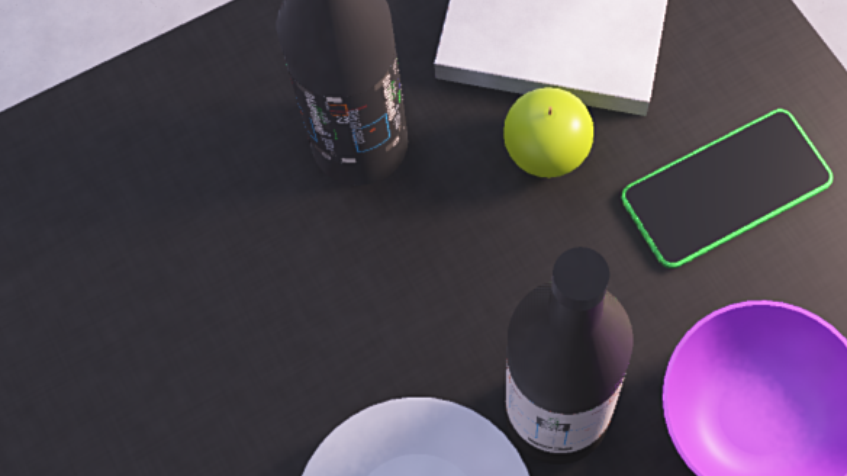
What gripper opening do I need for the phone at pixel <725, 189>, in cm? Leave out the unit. 7.3
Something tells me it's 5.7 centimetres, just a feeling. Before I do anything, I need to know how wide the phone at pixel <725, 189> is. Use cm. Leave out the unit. 7.3
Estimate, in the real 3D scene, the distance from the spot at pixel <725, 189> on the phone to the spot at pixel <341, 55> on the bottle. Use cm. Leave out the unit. 33.7
